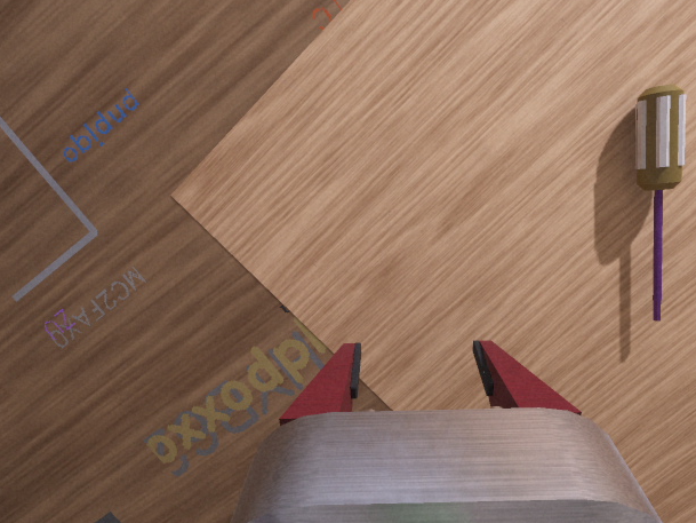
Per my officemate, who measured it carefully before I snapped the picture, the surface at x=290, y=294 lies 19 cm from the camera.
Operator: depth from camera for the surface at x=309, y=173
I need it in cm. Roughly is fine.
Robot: 18 cm.
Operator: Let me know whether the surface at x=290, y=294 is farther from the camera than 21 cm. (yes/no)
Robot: No.
